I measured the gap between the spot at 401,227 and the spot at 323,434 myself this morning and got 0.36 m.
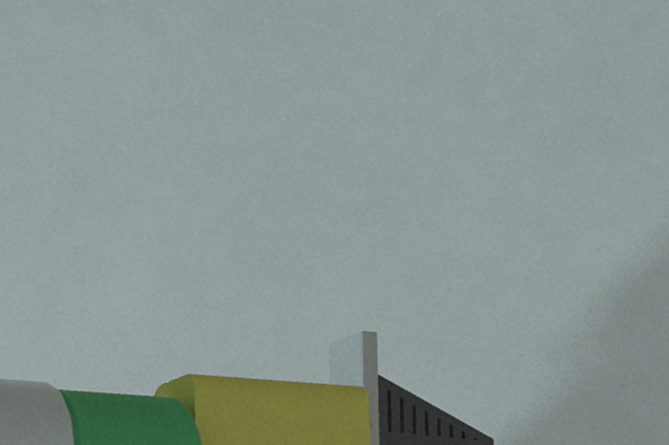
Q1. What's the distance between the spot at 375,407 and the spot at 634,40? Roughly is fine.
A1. 0.41 m

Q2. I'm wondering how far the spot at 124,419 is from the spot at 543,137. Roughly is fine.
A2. 0.44 m

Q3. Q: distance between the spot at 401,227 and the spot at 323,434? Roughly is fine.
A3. 0.36 m

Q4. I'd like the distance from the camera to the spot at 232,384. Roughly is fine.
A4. 0.99 m

